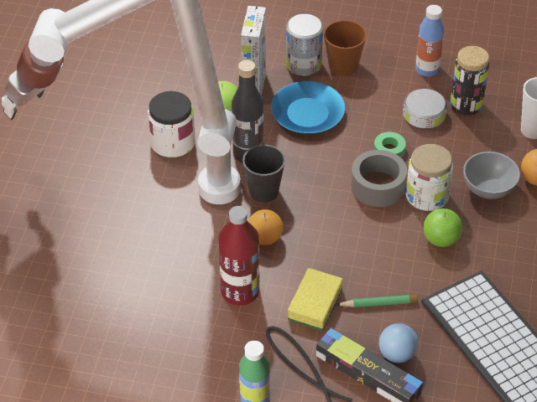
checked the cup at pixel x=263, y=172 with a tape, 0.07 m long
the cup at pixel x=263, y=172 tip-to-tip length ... 0.07 m
